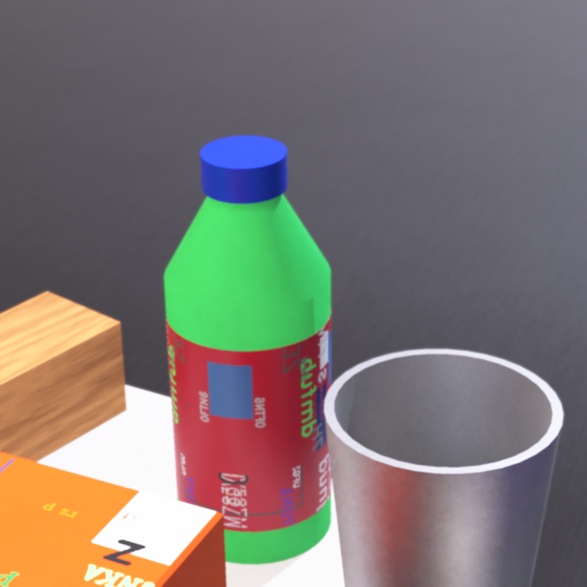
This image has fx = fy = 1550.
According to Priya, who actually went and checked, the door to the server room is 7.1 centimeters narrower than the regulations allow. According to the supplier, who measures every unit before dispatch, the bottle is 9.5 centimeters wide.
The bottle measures 9.5 centimeters across.
